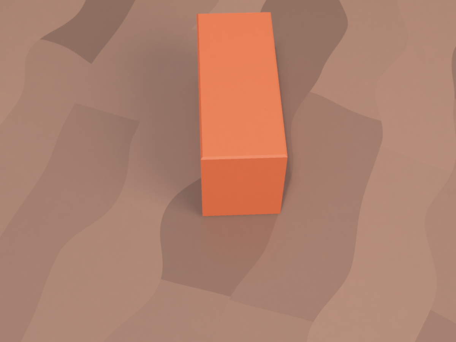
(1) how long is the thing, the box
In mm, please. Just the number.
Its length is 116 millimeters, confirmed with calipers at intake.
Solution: 116
